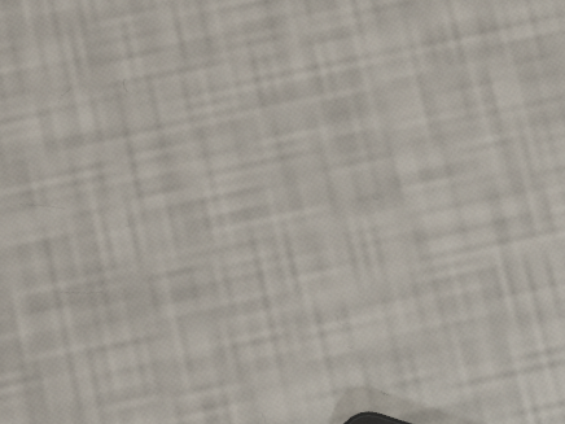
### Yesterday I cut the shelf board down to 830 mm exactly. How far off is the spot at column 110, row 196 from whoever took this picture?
935 mm

